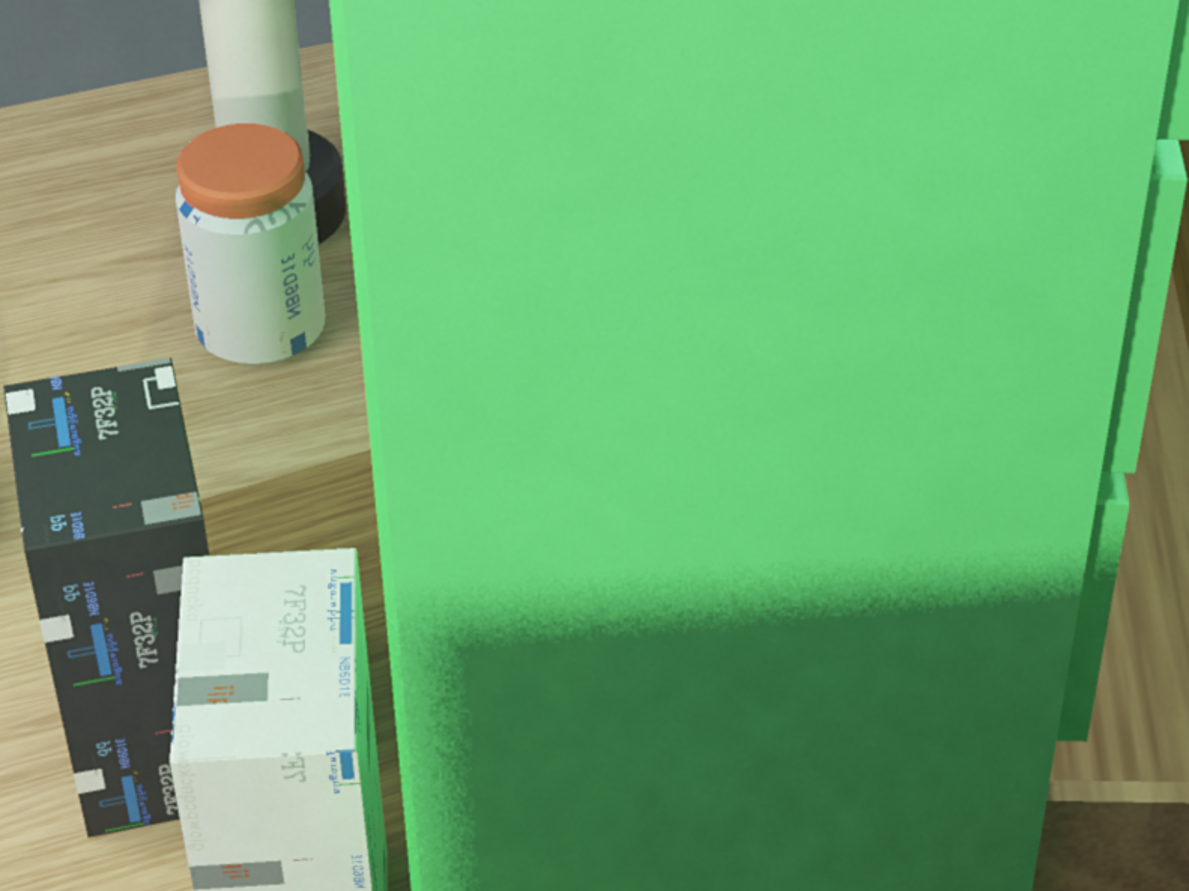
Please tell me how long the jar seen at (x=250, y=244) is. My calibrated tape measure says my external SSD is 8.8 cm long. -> 11.4 cm
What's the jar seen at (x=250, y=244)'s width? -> 6 cm
